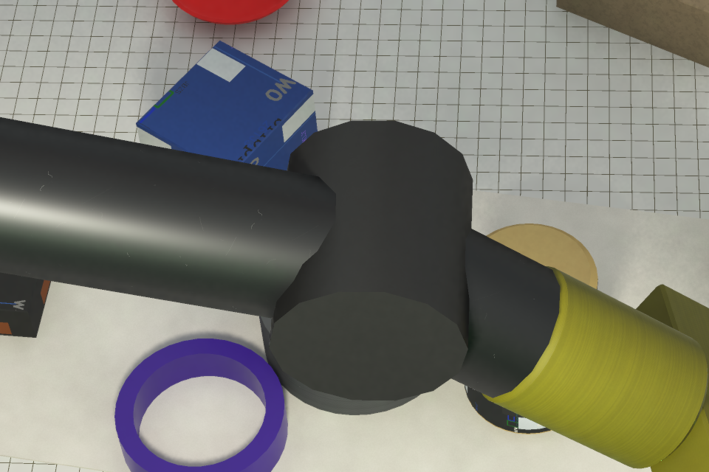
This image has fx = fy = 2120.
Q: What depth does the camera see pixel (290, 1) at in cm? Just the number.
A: 143.2
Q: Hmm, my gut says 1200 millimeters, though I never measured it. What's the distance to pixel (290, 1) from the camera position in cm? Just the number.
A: 143.2
